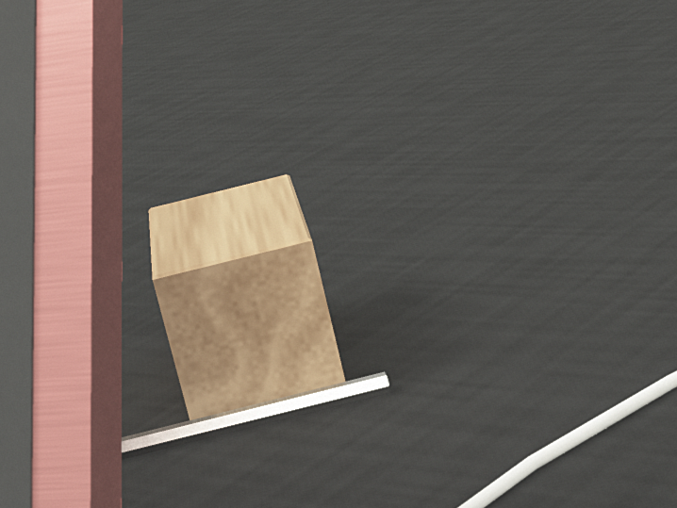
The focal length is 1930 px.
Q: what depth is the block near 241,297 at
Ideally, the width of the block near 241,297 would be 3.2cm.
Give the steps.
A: Actual span ≈ 3.9 cm
Edge pixels: (162, 316), (320, 276)
Span in pixels = √((320 − 162)² + (316 − 276)²) = 163 px
Depth = focal length × actual span ÷ span in pixels = 1930 × 3.9 ÷ 163 = 46.2 cm
